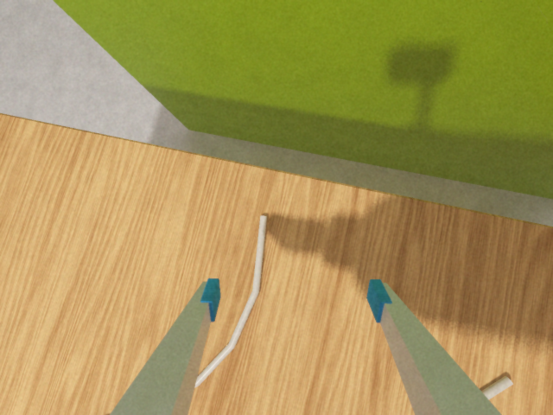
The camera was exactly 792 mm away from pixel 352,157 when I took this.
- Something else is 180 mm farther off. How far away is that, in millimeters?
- 972 mm
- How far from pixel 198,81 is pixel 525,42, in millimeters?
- roughly 518 mm
